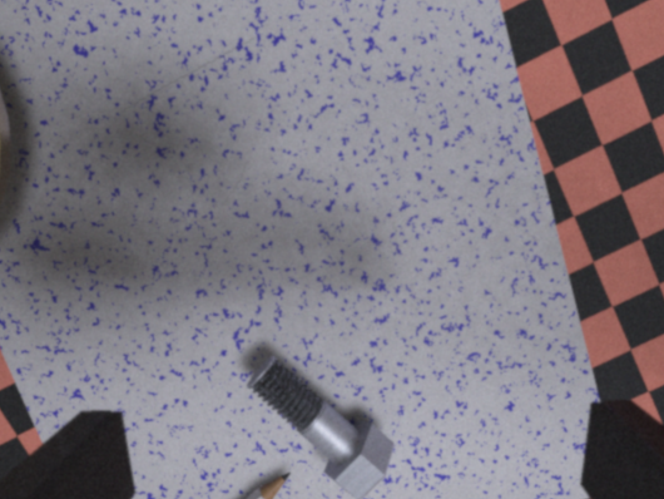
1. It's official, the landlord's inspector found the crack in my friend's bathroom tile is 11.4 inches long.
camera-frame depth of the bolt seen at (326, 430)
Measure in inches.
6.3 inches
